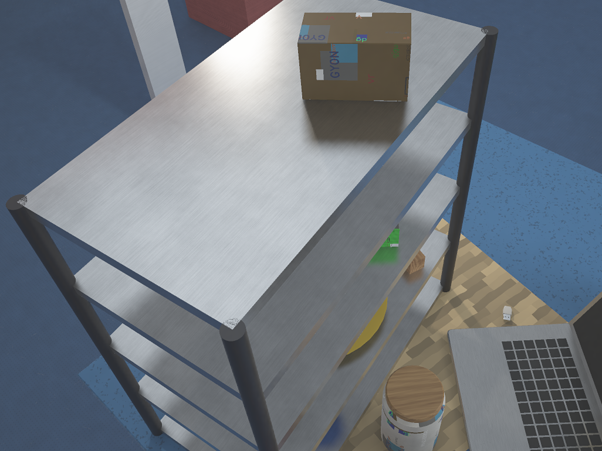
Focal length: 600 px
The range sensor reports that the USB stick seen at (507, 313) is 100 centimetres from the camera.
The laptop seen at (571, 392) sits 90 centimetres from the camera.
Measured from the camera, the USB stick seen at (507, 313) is 100 centimetres away.
